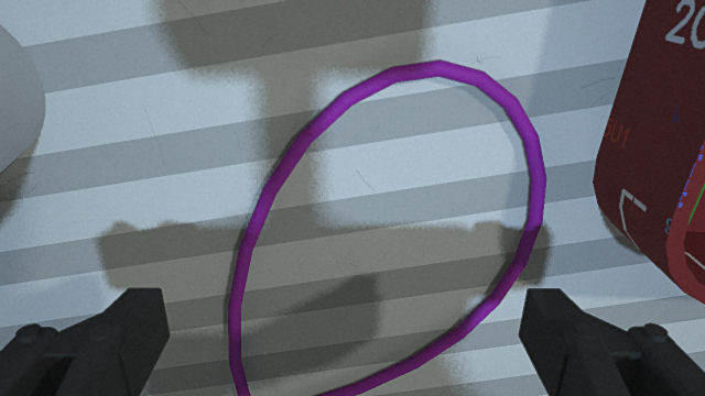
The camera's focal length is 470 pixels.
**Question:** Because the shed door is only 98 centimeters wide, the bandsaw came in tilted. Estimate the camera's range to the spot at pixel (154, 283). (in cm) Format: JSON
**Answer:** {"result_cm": 18.4}

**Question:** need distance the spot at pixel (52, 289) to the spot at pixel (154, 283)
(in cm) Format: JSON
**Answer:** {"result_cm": 4}

